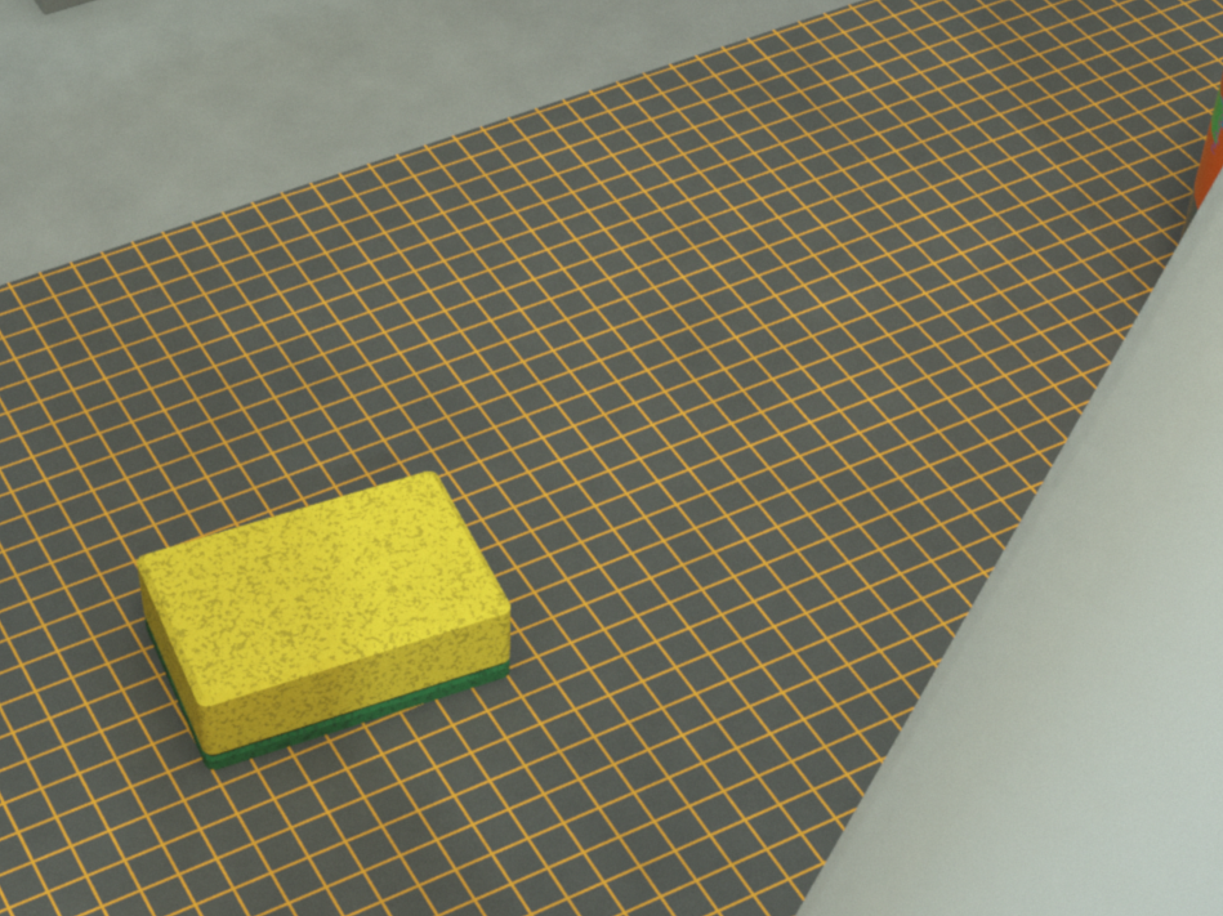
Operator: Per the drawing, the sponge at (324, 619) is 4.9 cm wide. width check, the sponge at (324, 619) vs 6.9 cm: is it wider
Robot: no
